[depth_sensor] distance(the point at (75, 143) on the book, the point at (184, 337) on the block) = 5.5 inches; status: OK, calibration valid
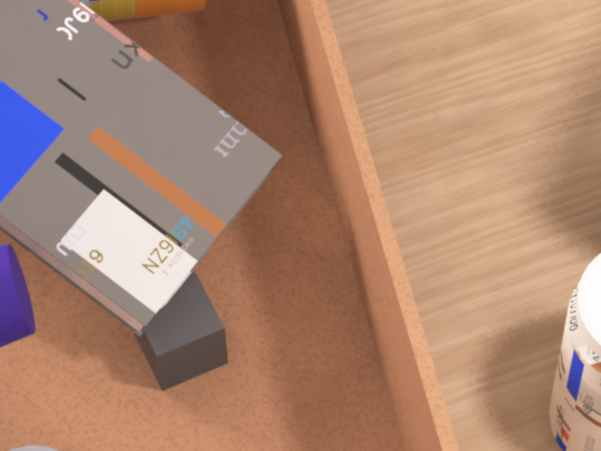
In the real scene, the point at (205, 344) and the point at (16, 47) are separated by 8.8 inches, point to point.
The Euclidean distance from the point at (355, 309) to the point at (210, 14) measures 10.6 inches.
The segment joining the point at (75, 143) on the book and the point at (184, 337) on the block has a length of 5.5 inches.
